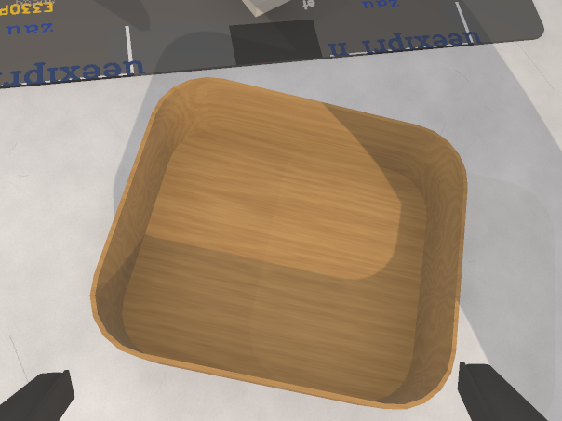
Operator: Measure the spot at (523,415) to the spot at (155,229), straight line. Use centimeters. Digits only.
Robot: 24.1
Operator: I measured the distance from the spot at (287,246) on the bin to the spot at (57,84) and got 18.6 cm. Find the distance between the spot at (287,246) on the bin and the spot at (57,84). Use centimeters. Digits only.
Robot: 18.6
